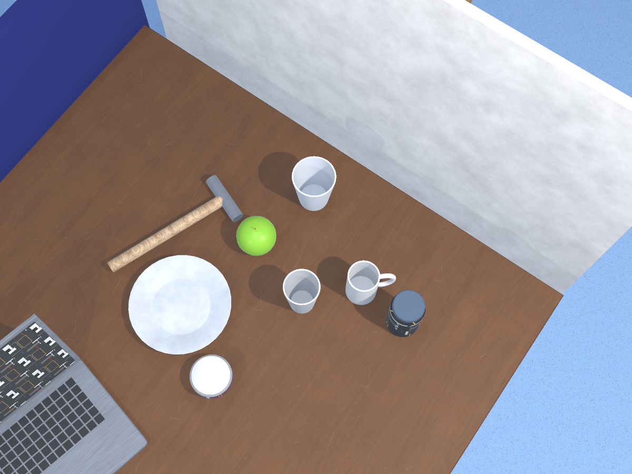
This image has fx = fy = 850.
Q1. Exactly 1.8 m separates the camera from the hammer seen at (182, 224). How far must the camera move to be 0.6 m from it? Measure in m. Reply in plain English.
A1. That would be 1.2 m.

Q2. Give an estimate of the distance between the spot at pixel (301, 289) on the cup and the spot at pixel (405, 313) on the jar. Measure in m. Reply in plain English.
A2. 0.25 m

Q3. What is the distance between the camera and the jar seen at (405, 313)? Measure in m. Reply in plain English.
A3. Depth: 1.63 m.

